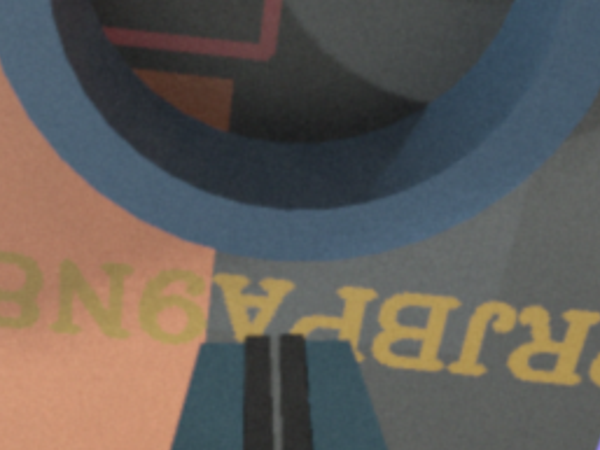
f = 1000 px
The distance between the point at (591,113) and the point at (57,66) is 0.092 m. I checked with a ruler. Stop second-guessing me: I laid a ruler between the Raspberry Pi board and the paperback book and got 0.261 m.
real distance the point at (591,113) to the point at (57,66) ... 0.092 m
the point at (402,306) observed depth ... 0.198 m
